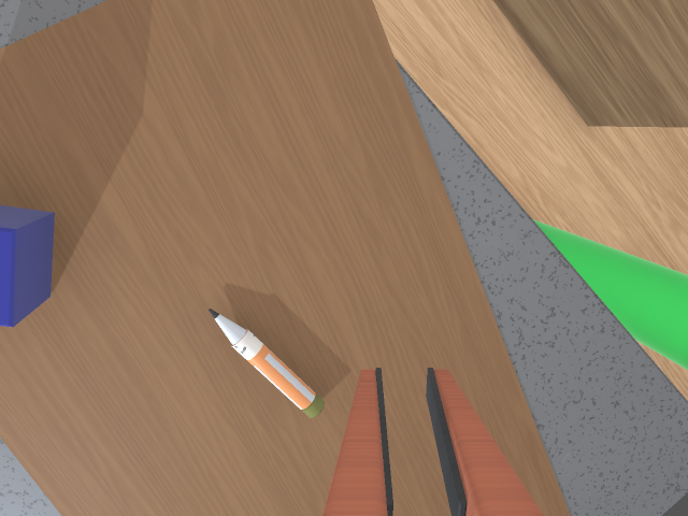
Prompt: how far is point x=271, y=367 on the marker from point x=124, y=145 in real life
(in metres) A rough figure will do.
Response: 0.14

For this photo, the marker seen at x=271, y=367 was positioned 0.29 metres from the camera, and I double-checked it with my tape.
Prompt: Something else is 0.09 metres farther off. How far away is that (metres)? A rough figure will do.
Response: 0.38

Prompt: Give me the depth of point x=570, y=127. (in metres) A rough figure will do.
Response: 0.92

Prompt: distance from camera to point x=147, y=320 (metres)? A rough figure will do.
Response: 0.29

